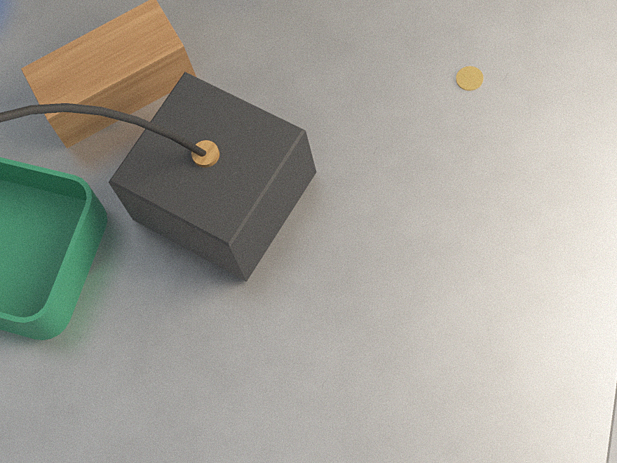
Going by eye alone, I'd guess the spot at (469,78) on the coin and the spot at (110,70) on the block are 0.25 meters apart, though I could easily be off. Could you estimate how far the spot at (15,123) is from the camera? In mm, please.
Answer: 1074
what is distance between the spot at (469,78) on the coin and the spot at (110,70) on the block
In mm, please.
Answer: 311
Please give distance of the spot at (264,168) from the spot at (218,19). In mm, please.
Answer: 219
